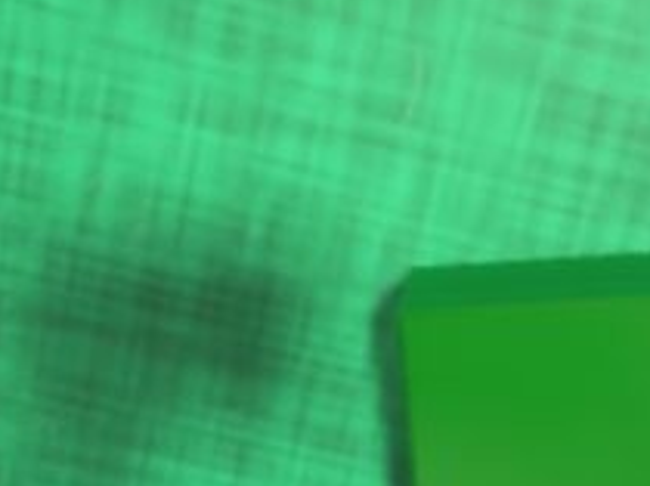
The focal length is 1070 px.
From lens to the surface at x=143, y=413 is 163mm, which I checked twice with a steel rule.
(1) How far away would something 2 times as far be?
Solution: 326mm
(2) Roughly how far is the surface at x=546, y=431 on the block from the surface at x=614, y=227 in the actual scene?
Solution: 33mm
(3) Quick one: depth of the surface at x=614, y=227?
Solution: 145mm
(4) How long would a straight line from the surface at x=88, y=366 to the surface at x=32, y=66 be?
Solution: 43mm
